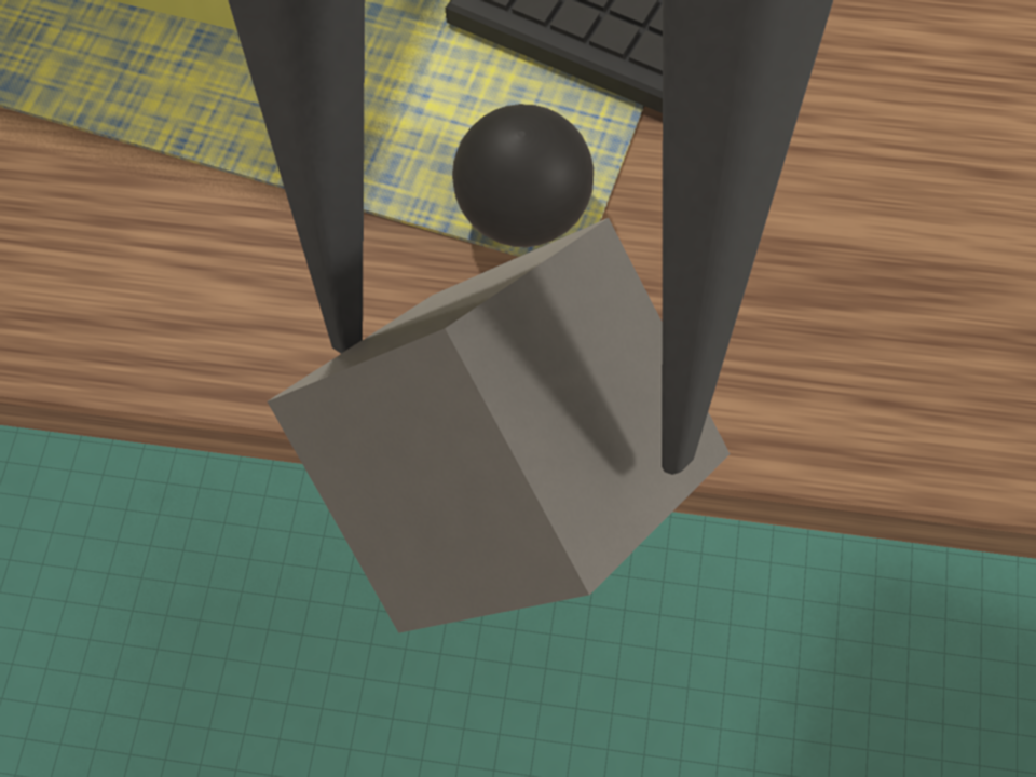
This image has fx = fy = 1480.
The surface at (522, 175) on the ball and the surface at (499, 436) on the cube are 0.337 m apart.
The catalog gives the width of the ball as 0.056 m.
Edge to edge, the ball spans 0.056 m.
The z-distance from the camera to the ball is 0.574 m.
